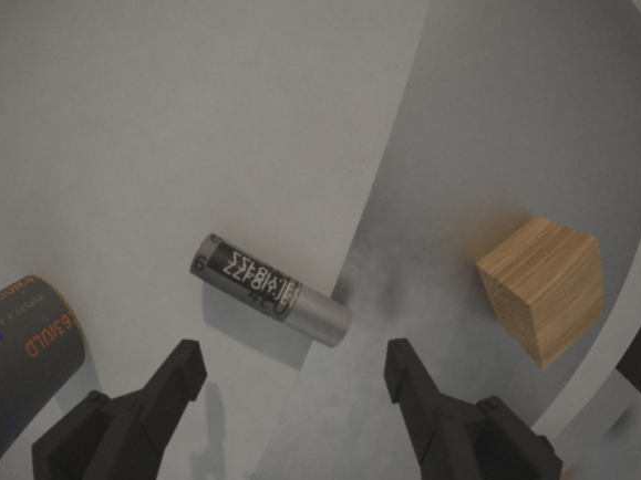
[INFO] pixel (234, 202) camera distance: 0.11 meters
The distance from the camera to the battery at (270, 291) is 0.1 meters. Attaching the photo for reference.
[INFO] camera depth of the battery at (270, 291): 0.1 meters
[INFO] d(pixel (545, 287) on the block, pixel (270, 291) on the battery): 0.1 meters
